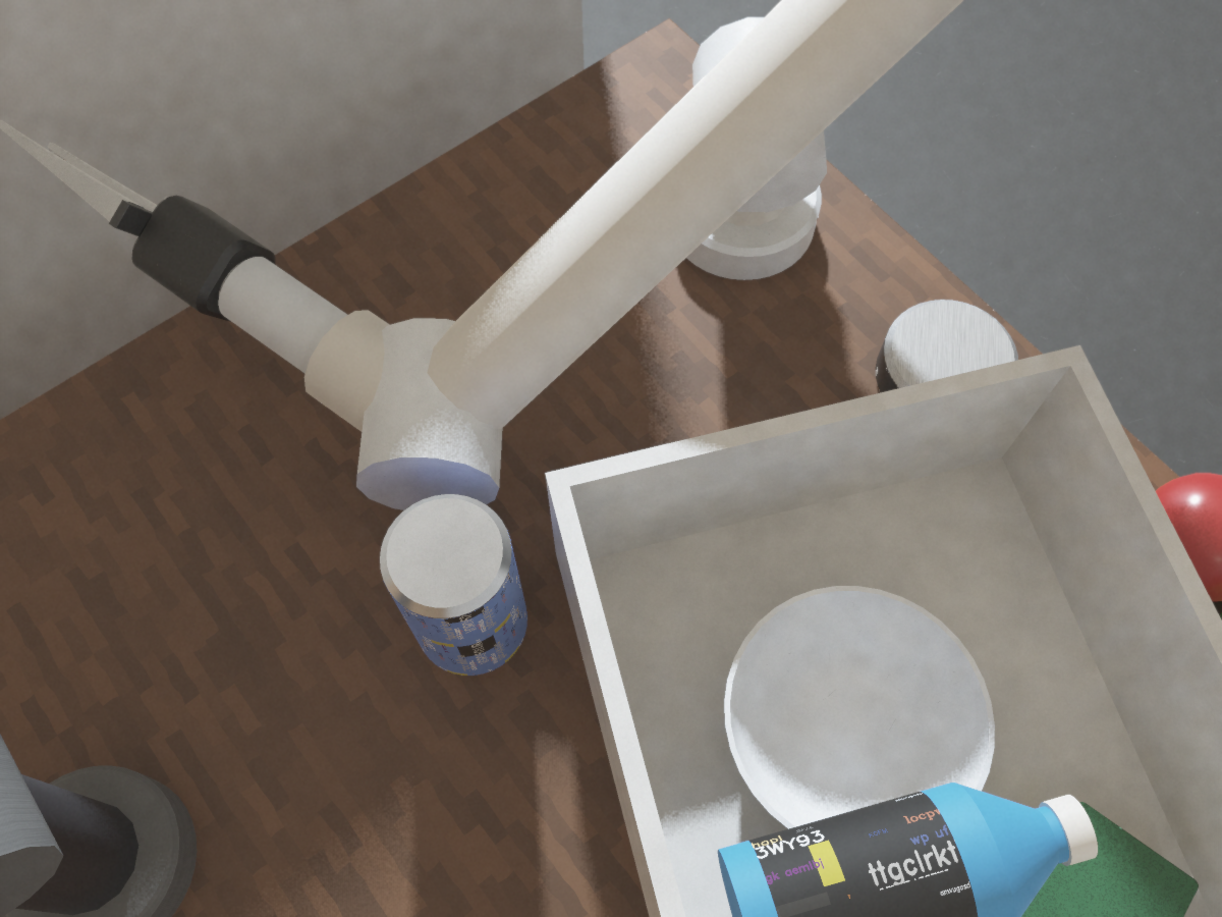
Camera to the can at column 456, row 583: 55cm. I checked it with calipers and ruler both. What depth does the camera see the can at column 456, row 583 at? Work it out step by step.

Distance = 55.0 cm (given)
Answer: 55.0 cm
